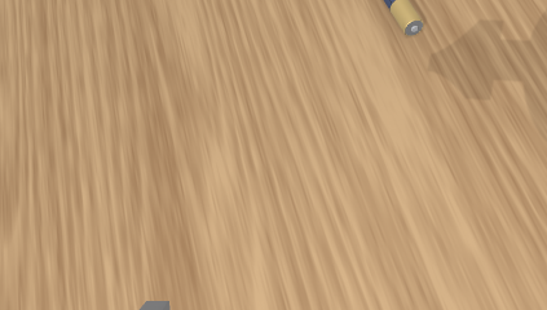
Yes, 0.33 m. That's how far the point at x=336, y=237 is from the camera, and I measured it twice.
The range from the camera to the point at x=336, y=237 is 0.33 m.
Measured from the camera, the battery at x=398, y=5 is 0.377 m away.
